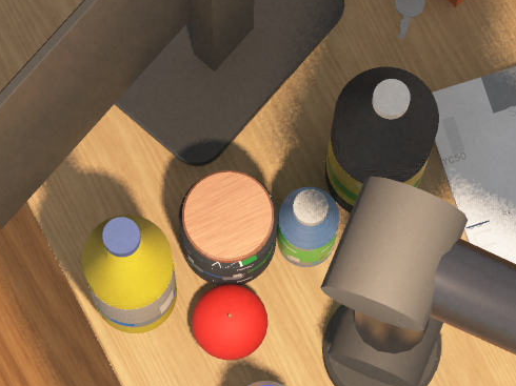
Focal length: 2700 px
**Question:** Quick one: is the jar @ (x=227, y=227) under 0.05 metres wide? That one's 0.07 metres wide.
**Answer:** No

